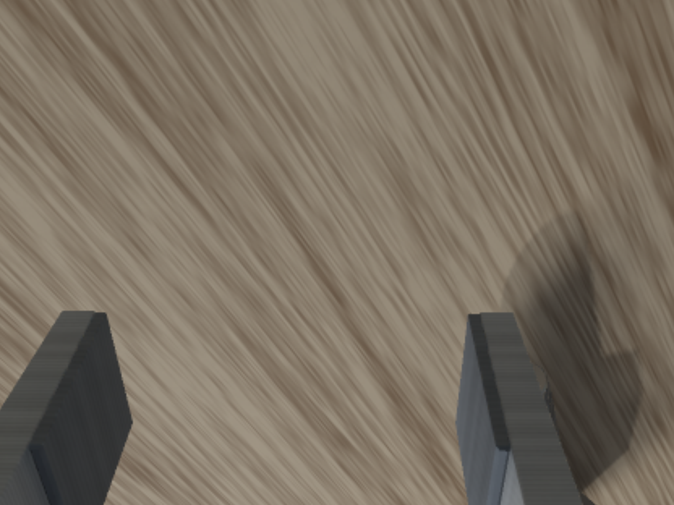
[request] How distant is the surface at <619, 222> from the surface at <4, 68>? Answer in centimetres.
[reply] 13.3 centimetres
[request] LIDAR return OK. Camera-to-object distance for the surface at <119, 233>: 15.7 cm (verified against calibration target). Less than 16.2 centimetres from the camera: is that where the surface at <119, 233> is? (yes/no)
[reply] Yes
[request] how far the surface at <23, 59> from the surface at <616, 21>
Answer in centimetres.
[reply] 11.1 centimetres
